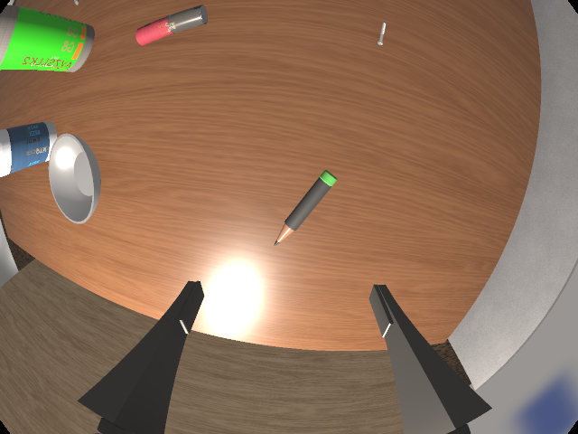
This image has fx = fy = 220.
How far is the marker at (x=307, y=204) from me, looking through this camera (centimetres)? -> 19 cm
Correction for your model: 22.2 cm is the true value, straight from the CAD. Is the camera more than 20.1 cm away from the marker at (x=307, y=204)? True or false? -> true
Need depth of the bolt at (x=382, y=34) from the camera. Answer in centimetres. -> 16 cm
